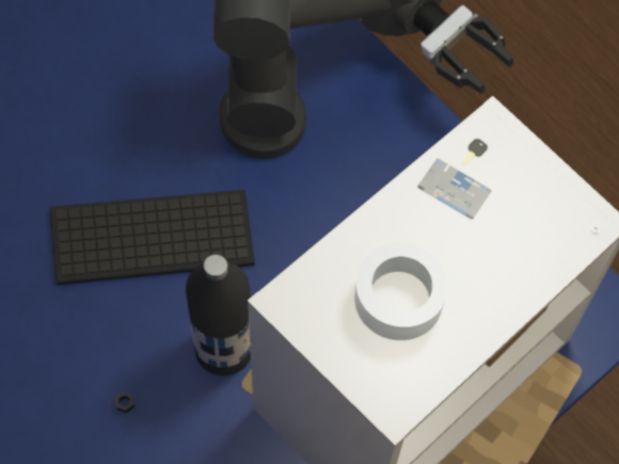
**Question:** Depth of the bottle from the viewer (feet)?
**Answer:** about 6.2 feet

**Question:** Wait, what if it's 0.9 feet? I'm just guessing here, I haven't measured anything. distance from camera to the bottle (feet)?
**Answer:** about 6.2 feet

